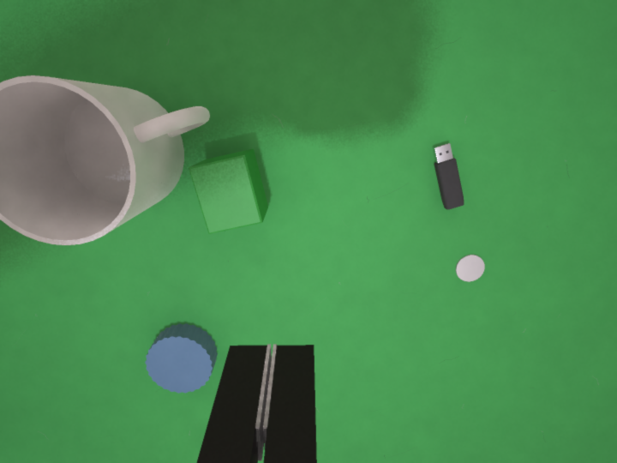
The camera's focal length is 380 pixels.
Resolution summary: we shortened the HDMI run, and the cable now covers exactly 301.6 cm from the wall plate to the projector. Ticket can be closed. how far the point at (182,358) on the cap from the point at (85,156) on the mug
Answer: 17.9 cm
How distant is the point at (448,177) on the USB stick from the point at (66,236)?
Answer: 26.2 cm
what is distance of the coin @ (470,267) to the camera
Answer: 32.4 cm
